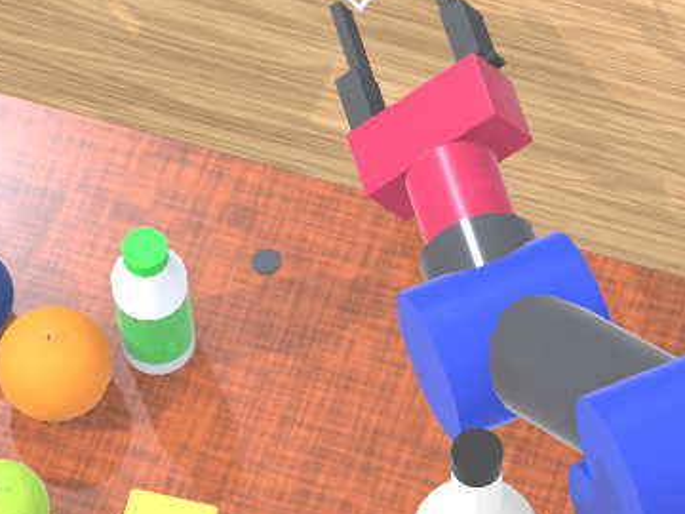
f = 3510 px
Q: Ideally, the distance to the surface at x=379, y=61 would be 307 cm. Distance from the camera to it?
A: About 277 cm from the camera.
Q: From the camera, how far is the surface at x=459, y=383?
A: Close to 217 cm.
